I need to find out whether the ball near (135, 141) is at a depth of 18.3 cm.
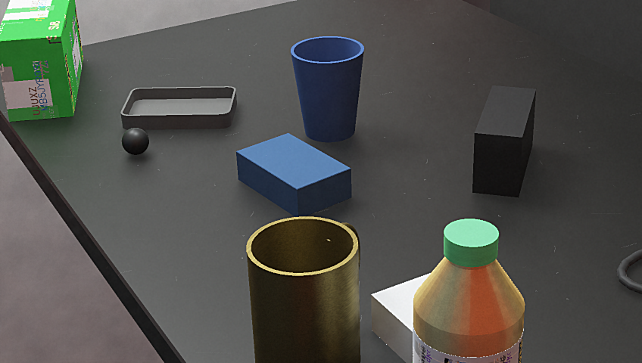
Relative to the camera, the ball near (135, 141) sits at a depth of 101.7 cm.
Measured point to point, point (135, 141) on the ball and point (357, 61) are 22.3 cm apart.
